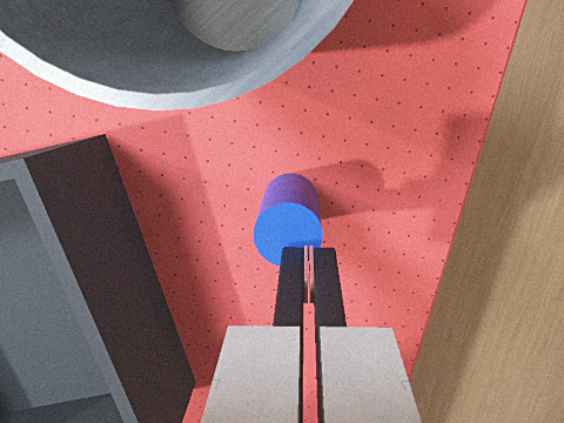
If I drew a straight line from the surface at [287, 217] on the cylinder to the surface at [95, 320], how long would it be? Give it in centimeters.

8.1 cm.

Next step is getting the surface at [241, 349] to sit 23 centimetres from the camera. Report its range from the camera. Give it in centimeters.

9.8 cm.

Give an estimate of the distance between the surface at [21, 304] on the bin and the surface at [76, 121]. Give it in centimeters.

10.2 cm.

